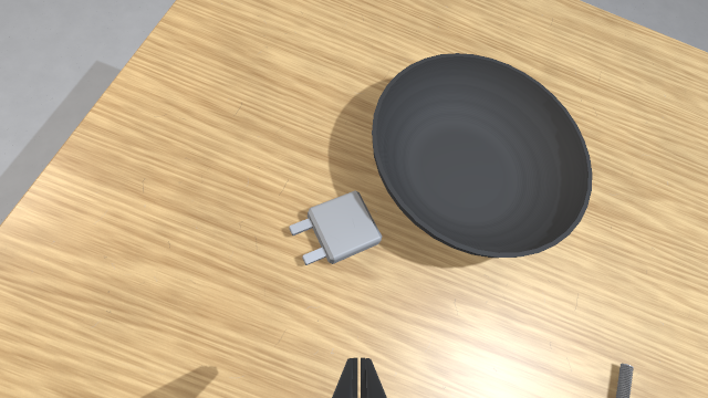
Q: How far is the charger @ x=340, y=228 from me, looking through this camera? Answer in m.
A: roughly 0.282 m
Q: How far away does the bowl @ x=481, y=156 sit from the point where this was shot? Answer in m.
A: roughly 0.336 m
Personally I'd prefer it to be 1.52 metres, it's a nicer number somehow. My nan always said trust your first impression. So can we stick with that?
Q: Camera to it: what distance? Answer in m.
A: roughly 0.336 m
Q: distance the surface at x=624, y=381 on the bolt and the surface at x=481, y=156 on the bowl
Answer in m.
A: roughly 0.182 m
